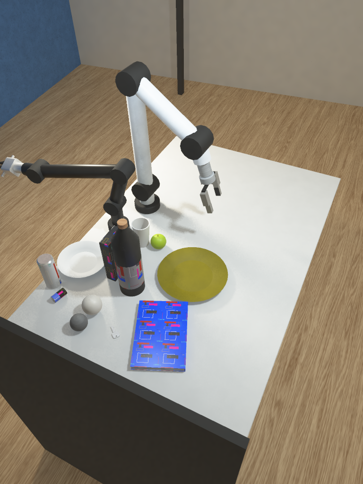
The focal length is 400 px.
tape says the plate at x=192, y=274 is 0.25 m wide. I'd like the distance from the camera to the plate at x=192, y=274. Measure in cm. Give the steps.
Physical span: about 25.0 cm (from the question)
Edges: (157, 274), (227, 274)
Span in the image = 227 - 157 = 70 px
Depth = focal length * physical span / span in the image = 400 * 25.0 / 70 = 142.9 cm
